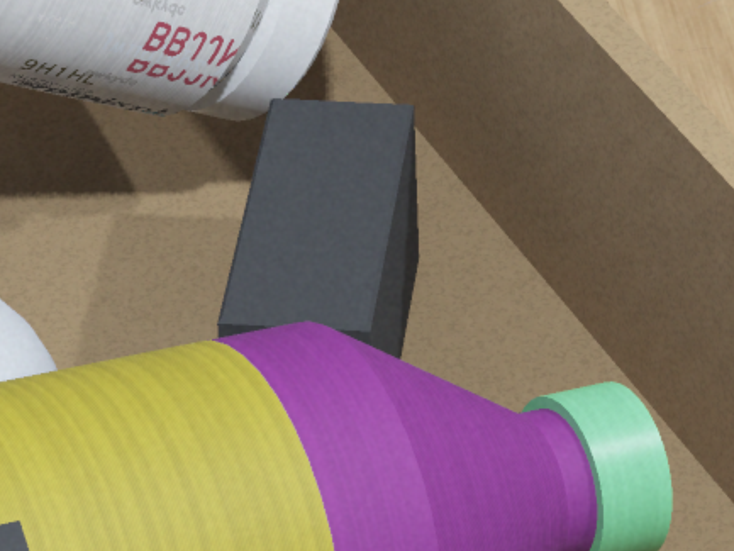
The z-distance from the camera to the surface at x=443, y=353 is 82 cm.
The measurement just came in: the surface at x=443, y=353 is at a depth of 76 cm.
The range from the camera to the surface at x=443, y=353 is 76 cm.
